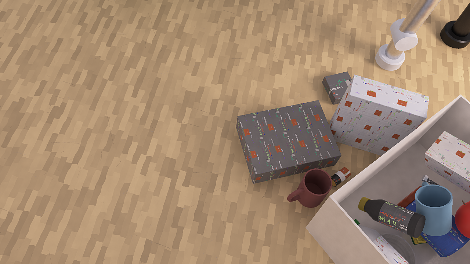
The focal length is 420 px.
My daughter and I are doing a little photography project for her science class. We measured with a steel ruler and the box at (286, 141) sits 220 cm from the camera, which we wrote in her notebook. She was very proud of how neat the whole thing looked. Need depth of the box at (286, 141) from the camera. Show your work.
Distance = 220.0 cm, as given
So the depth is 220.0 cm.
